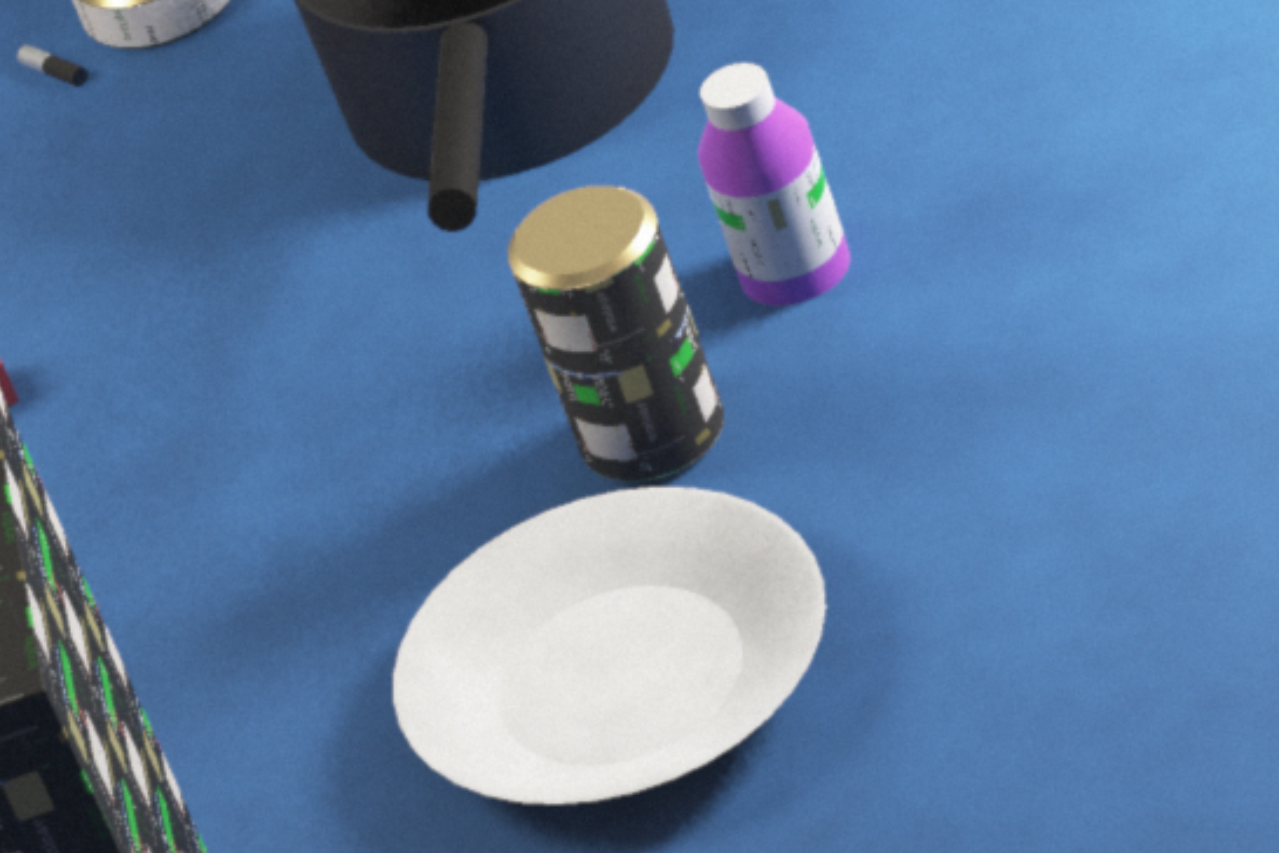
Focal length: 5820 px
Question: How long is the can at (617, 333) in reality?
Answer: 0.13 metres.

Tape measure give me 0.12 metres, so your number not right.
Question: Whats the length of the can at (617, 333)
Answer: 0.12 metres.

